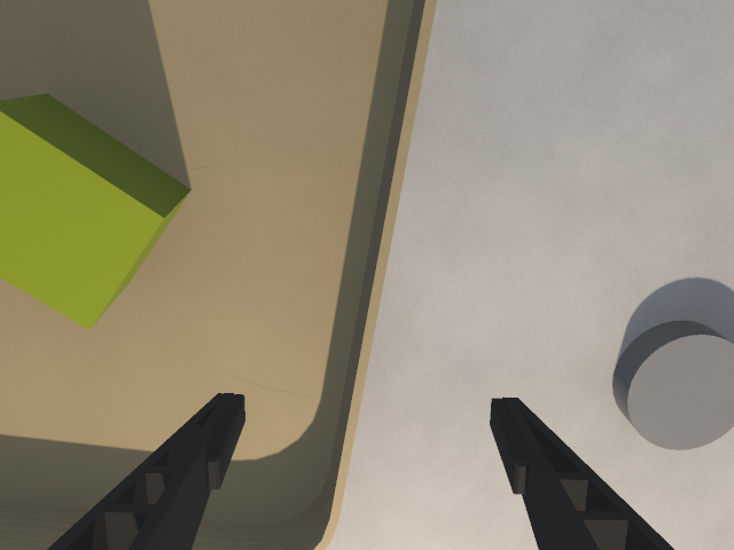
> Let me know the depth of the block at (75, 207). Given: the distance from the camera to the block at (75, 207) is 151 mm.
151 mm.
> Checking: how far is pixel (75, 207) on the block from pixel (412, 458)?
126 mm.
